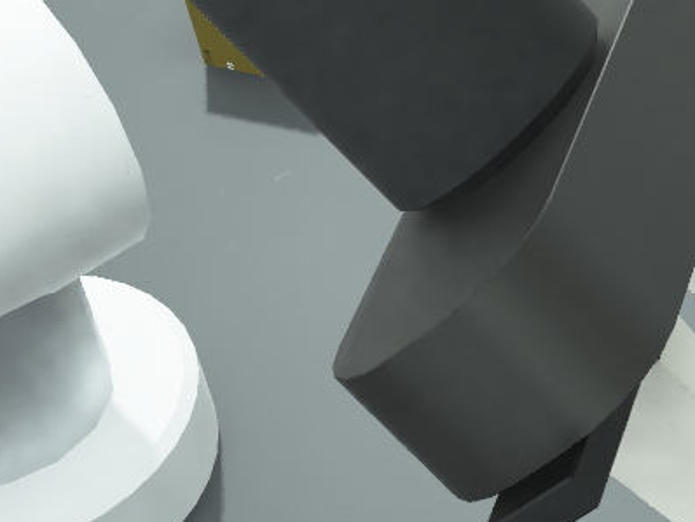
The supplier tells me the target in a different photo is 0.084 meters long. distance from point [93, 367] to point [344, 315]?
0.108 meters
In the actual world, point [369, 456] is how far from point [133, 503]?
0.082 meters
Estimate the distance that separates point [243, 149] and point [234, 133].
0.011 meters
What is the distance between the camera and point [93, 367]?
1.042 meters
